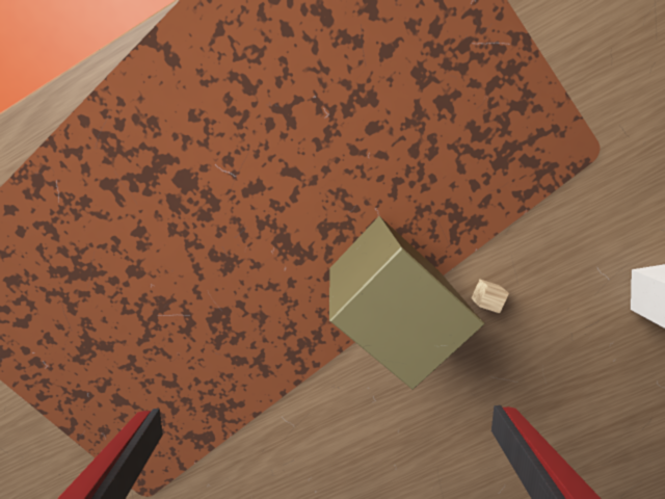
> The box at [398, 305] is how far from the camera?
20.2 centimetres
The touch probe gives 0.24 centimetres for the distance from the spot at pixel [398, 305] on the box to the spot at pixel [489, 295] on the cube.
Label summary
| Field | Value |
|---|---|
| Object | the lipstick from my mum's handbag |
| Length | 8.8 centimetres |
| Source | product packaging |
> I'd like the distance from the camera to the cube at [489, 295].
28.5 centimetres
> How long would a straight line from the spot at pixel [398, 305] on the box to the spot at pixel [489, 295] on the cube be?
That 0.24 centimetres doesn't fit this picture. I'd estimate 11.6 centimetres.
